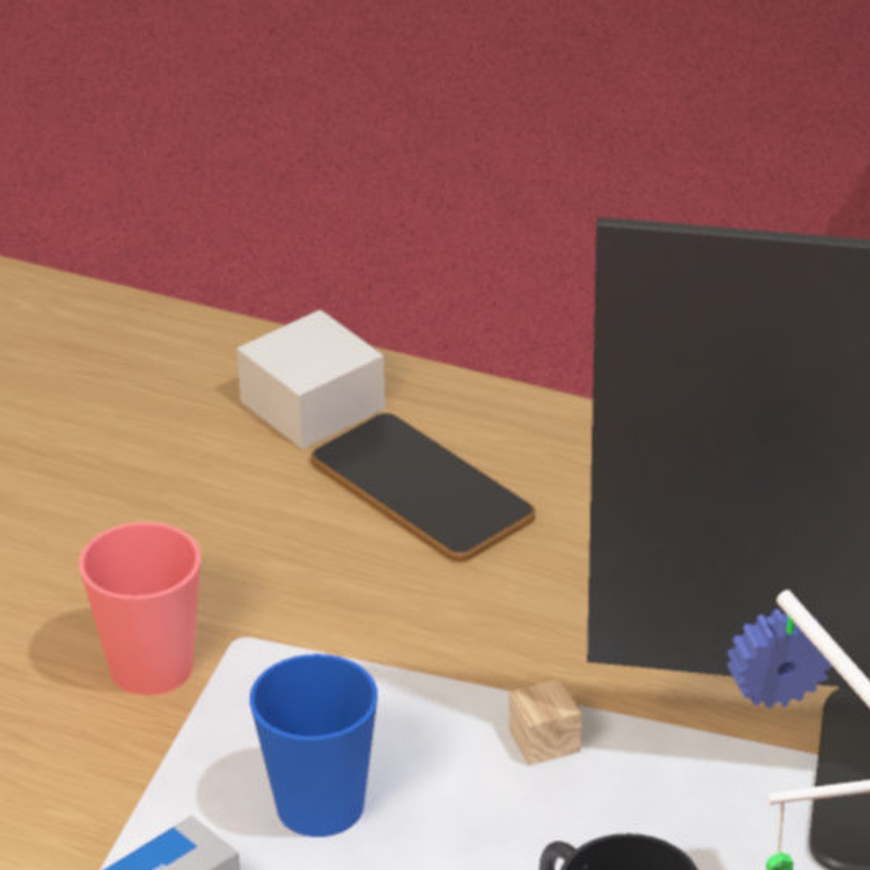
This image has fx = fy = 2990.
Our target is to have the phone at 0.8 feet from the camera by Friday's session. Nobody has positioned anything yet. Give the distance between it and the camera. 6.8 feet
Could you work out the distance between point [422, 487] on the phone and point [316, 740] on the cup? 1.2 feet
